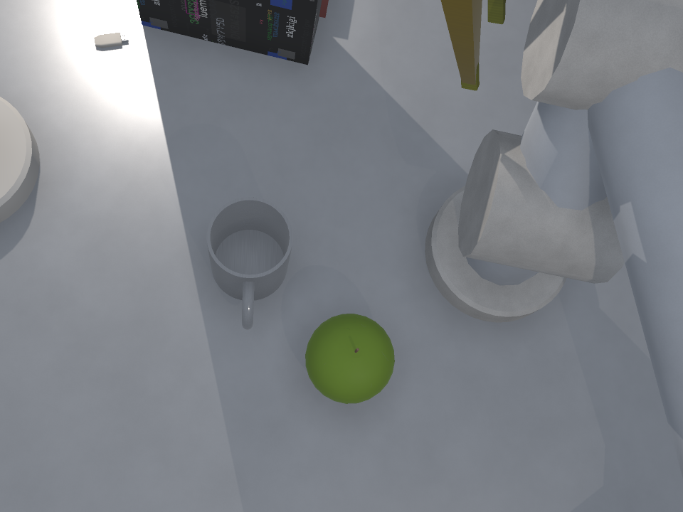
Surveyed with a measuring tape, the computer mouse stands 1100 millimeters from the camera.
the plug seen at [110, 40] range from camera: 750 millimeters
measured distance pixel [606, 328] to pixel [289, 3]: 452 millimeters
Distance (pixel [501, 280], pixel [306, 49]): 312 millimeters
